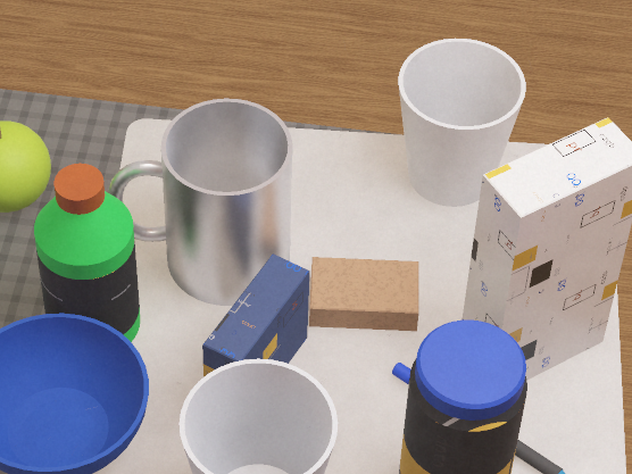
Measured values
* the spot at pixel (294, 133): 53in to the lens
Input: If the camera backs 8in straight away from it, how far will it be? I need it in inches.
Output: 61in
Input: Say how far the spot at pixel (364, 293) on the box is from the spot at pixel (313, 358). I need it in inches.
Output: 2.1in
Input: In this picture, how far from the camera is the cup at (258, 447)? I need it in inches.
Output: 45.3in
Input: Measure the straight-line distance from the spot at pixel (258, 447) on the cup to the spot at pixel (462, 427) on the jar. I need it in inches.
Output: 6.3in
